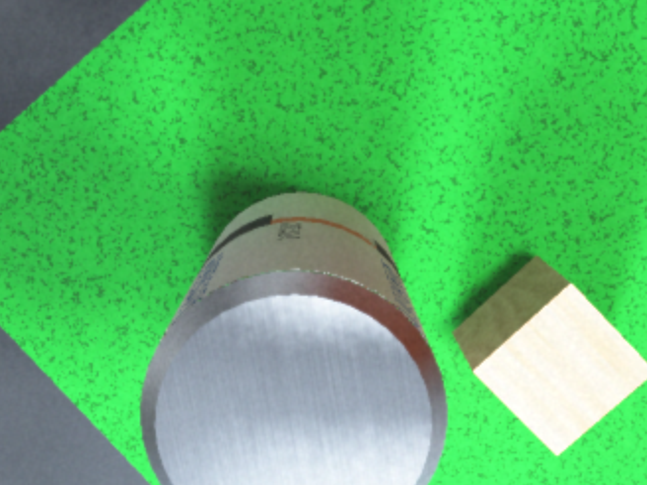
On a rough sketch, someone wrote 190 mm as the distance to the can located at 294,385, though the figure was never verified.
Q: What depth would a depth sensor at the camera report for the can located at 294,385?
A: 171 mm, roughly.
